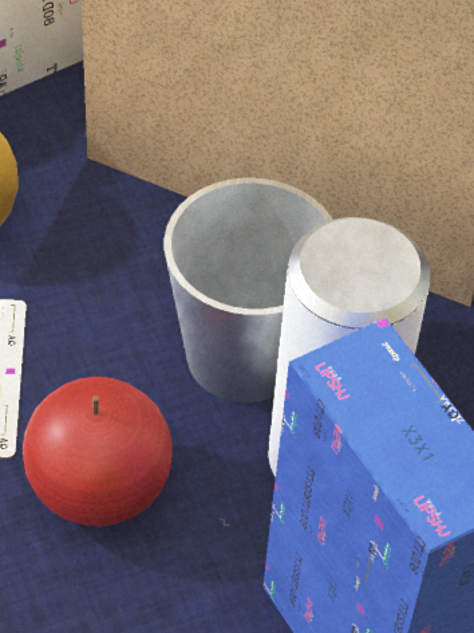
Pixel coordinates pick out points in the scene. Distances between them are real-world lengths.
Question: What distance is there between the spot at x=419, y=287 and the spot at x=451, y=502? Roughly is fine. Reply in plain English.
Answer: As the crow flies, the spot at x=419, y=287 to the spot at x=451, y=502 is 11 centimeters.

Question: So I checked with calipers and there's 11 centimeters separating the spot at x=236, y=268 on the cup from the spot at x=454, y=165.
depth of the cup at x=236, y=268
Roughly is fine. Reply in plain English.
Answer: The cup at x=236, y=268 sits 82 centimeters from the camera.

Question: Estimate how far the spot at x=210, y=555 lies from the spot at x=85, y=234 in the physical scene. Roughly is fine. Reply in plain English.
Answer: A string stretched from the spot at x=85, y=234 to the spot at x=210, y=555 would measure 19 centimeters.

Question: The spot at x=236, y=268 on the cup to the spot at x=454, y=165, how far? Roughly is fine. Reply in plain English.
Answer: The Euclidean distance from the spot at x=236, y=268 on the cup to the spot at x=454, y=165 measures 11 centimeters.

